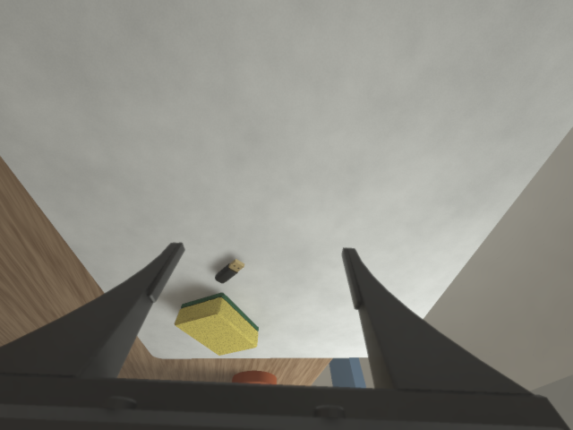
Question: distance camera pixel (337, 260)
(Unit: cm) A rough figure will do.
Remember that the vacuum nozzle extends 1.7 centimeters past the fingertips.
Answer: 24 centimeters.

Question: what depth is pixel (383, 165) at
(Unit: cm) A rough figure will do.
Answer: 17 centimeters.

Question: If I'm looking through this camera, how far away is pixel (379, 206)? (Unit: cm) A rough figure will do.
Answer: 19 centimeters.

